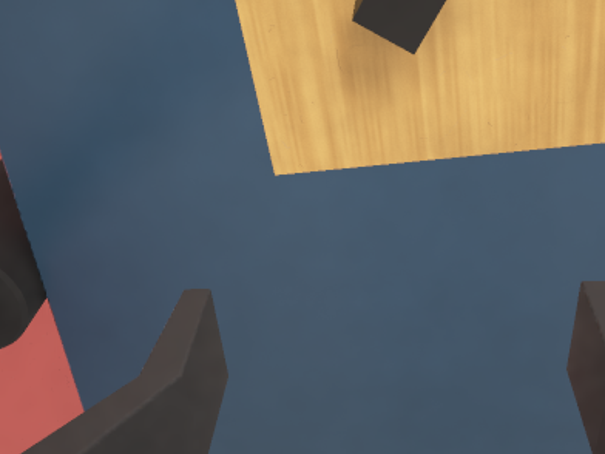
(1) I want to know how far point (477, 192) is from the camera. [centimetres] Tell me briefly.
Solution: Depth: 42.7 cm.
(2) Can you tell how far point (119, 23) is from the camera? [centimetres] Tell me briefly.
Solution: Looks like 39.7 cm.
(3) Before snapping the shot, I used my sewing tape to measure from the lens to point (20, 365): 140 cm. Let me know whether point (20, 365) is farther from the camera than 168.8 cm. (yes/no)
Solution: No.
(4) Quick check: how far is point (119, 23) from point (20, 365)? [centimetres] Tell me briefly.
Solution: 118.4 cm
